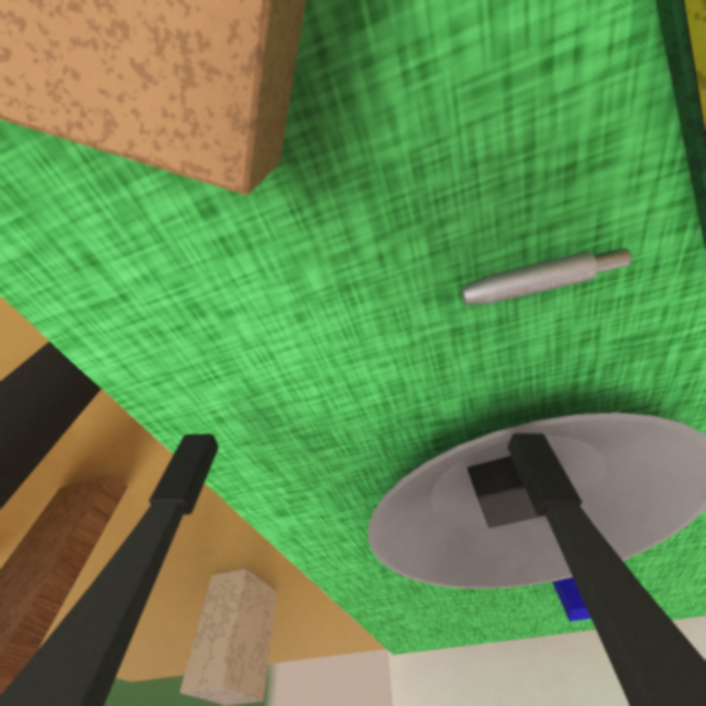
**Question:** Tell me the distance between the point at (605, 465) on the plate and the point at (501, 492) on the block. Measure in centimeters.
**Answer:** 6.2

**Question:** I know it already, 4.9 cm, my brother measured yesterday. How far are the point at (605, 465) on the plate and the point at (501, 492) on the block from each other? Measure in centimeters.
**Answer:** 4.9

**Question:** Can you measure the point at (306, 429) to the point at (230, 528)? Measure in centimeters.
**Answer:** 169.3

